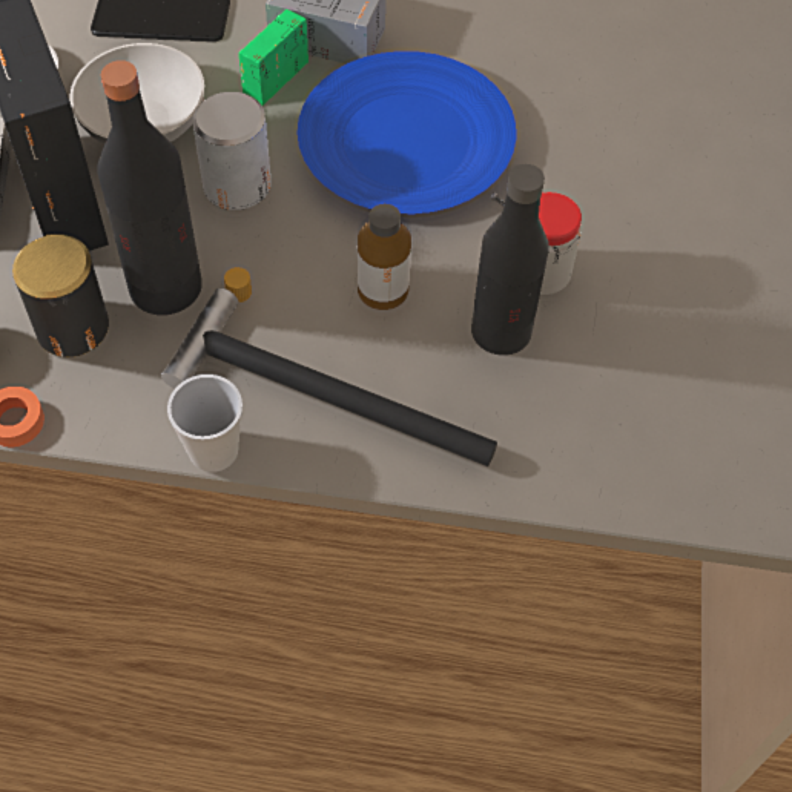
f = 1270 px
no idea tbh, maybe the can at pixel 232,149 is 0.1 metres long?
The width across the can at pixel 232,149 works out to 0.07 metres.
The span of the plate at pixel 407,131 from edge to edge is 0.24 metres.
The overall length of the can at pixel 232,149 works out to 0.12 metres.
